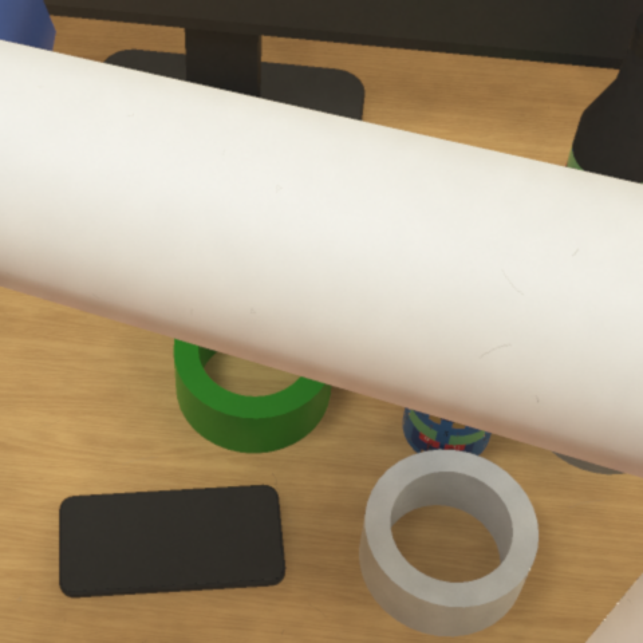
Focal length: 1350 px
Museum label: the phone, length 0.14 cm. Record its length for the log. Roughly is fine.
It looks closer to 0.14 m, so I'd double-check that 0.14 cm.
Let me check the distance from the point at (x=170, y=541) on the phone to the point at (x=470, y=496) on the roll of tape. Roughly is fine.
The distance is about 0.2 m.
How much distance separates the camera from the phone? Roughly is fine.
I'd estimate 0.88 m.
